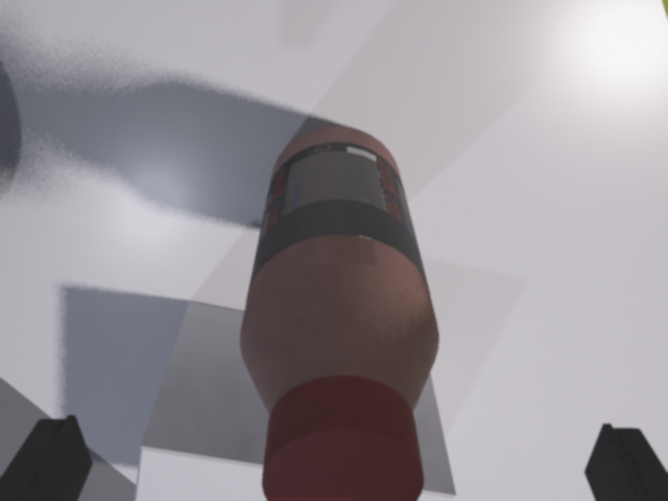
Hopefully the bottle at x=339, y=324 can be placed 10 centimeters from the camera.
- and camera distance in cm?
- about 12 centimeters
